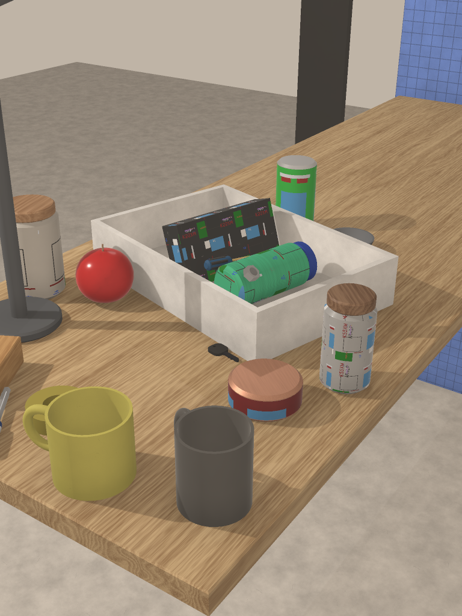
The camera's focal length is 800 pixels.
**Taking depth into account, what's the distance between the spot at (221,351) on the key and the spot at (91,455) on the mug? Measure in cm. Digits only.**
30.2

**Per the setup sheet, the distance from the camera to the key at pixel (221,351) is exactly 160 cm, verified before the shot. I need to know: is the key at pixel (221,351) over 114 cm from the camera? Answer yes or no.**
Yes.

